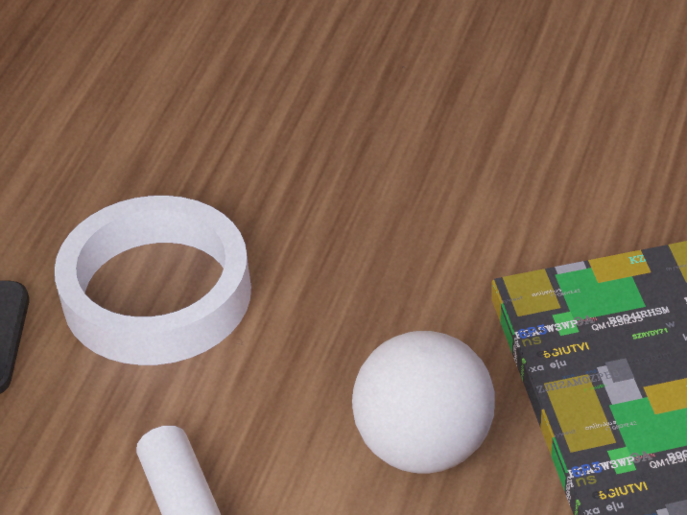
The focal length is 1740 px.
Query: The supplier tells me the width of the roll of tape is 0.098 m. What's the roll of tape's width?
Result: 0.098 m.
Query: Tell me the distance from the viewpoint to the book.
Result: 0.871 m.
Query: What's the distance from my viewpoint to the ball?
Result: 0.809 m.
